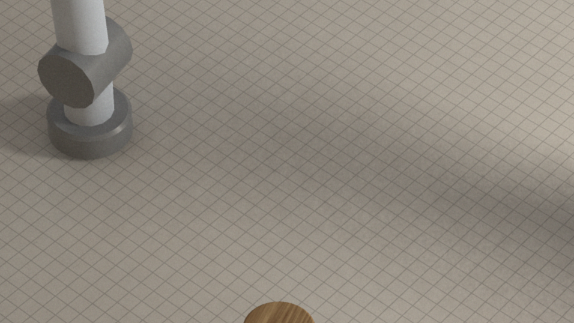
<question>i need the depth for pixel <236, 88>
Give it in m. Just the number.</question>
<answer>2.18</answer>
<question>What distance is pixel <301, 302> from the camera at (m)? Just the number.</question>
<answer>1.97</answer>
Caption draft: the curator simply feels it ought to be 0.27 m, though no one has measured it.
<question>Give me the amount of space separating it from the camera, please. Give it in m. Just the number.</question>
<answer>1.97</answer>
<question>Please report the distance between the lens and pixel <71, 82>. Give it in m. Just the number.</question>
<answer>2.03</answer>
